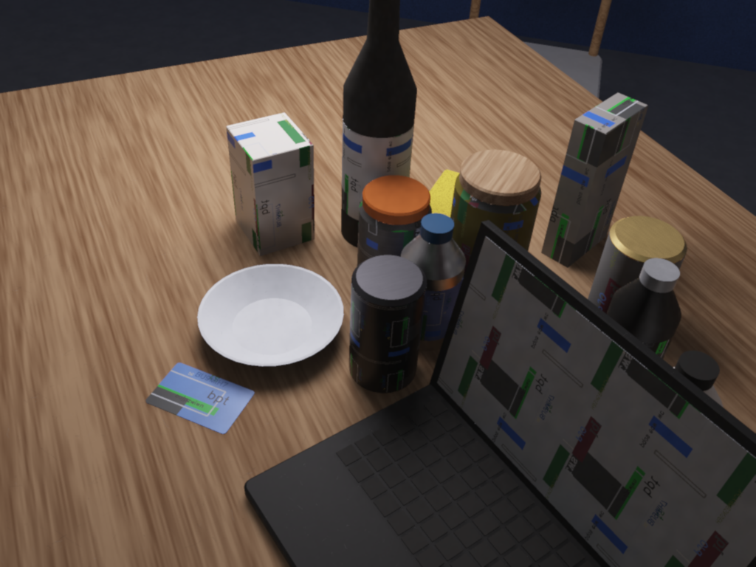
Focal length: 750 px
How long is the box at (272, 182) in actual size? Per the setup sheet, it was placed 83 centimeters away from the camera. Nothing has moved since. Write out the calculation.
Distance from the camera ≈ 83.0 cm, as given
Edges: (267, 116), (281, 249)
Size in pixels = sqrt((281 - 267)^2 + (249 - 116)^2) = 134 px
Actual size = distance from the camera * size in pixels / focal length = 83.0 * 134 / 750 = 14.8 cm
